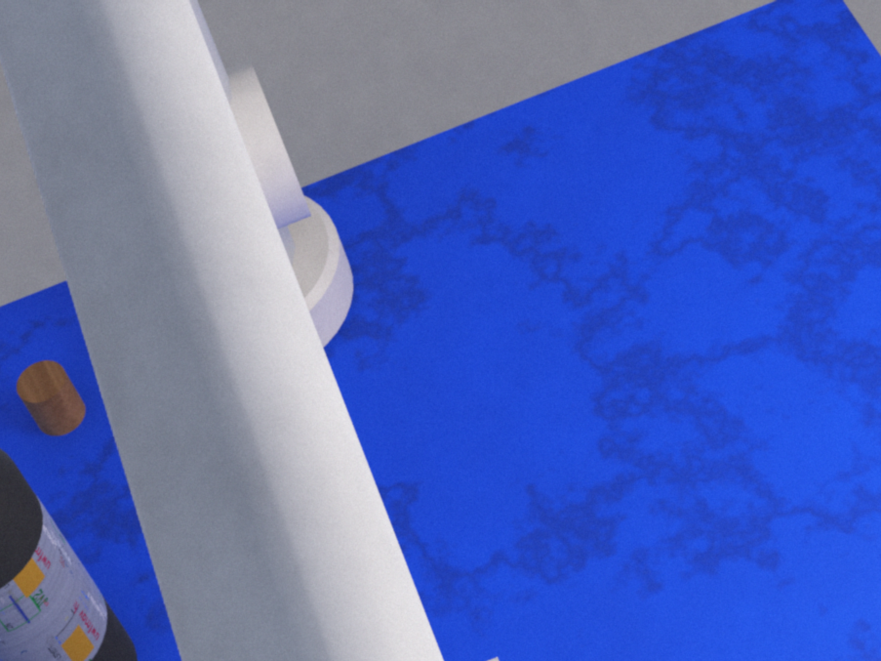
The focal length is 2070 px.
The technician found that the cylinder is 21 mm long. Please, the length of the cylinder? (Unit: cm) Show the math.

Physical size ≈ 2.1 cm (as stated)
Answer: 2.1 cm
